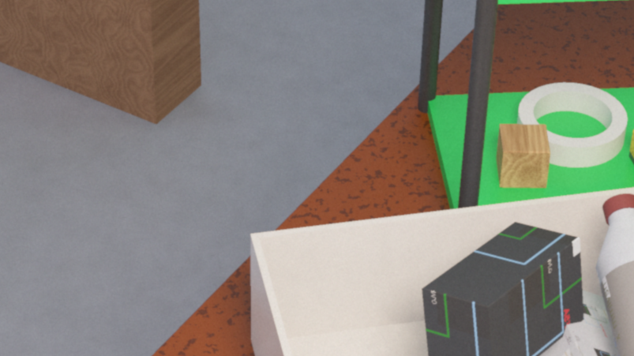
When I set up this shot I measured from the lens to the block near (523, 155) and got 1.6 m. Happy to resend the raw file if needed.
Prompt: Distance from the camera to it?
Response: 1.6 m.

